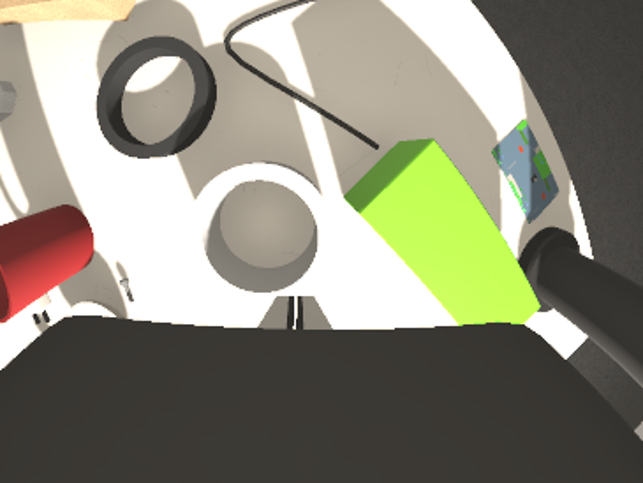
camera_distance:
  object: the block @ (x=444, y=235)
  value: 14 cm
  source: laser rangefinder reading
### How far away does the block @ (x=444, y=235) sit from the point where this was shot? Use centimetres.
14 cm.

